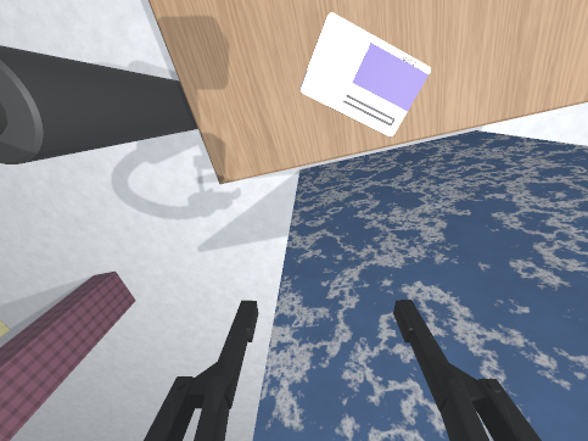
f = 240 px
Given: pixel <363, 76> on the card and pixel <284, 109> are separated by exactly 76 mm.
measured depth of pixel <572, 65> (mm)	194
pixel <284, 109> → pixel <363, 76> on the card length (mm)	76
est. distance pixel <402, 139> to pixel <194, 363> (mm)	2578
